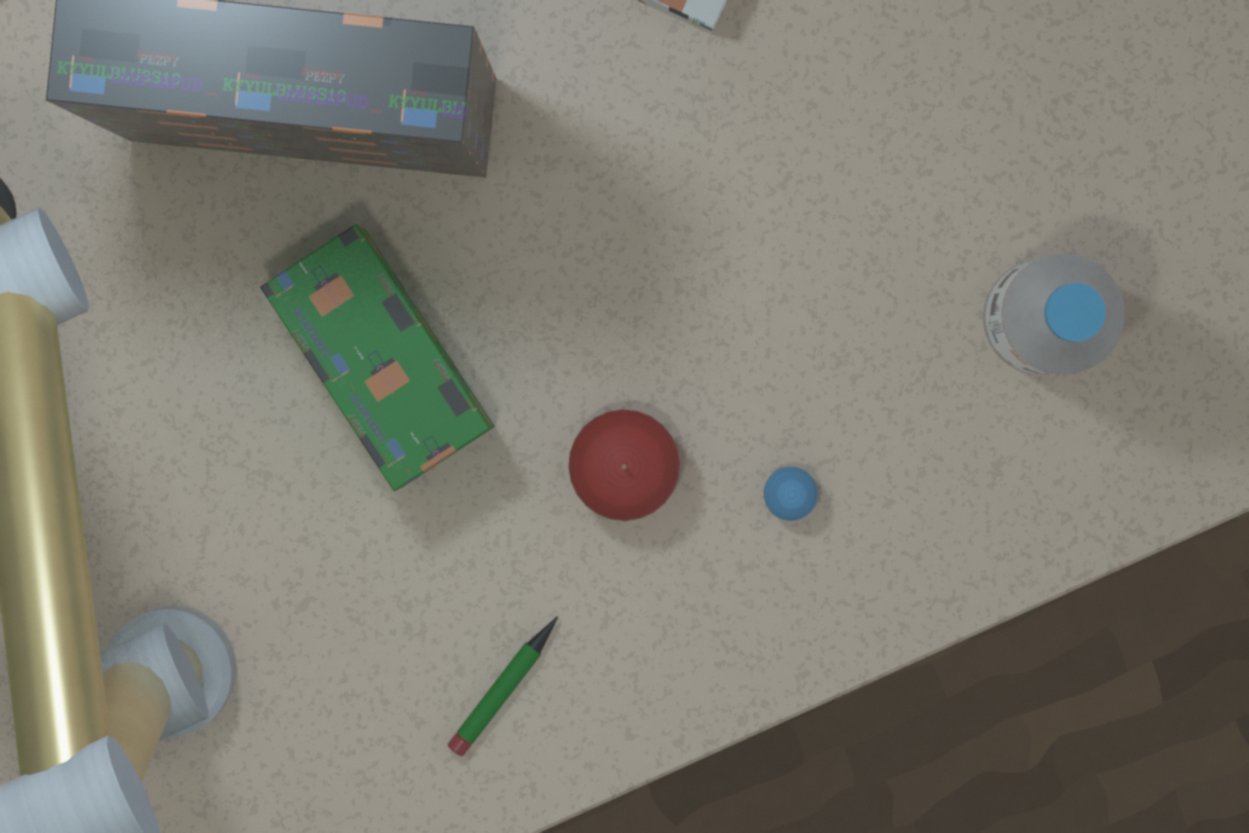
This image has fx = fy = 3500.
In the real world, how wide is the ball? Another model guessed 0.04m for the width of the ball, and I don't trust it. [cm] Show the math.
Distance from the camera ≈ 191.9 cm
Edges: (763, 493), (817, 493)
Apparent span = 817 - 763 = 54 px
Real span = distance from the camera × apparent span / focal length = 191.9 × 54 / 3500 = 3.0 cm
